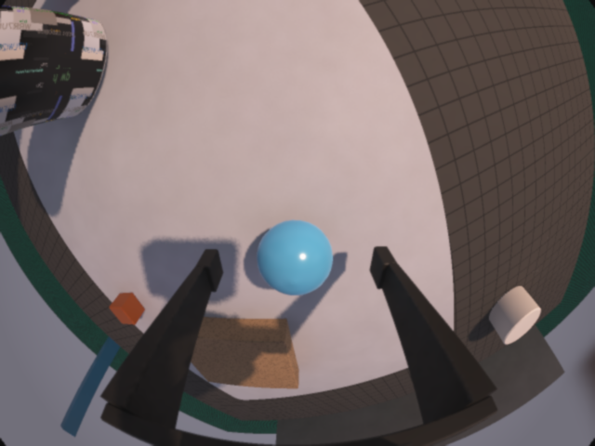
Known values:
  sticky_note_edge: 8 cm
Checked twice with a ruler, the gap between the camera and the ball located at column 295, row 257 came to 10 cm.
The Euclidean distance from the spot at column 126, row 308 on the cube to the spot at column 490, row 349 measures 47.1 cm.
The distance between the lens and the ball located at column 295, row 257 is 10 cm.
